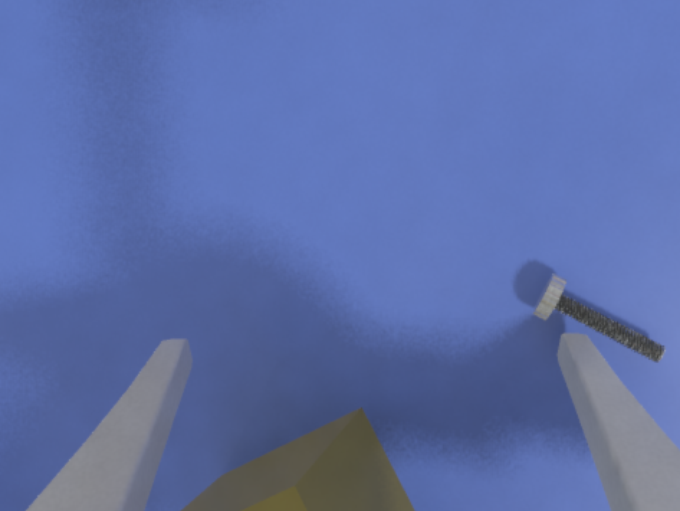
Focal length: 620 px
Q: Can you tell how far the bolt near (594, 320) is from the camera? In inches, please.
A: 4.9 inches
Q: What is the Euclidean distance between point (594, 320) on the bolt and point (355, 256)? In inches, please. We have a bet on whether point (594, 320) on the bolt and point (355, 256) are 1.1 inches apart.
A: 2.1 inches
